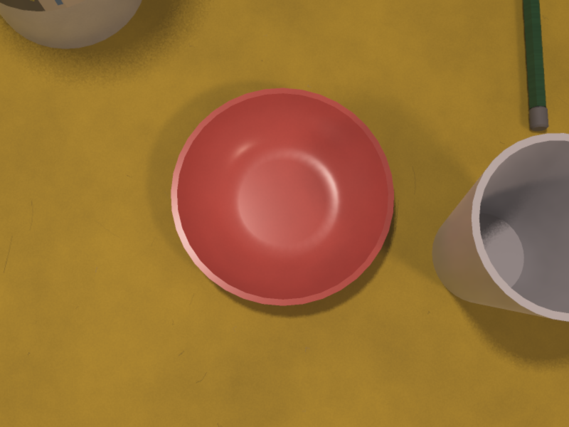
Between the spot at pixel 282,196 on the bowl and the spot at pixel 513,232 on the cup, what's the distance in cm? 12.5 cm
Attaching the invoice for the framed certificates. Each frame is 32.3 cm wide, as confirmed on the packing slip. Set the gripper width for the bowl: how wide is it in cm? 11.1 cm
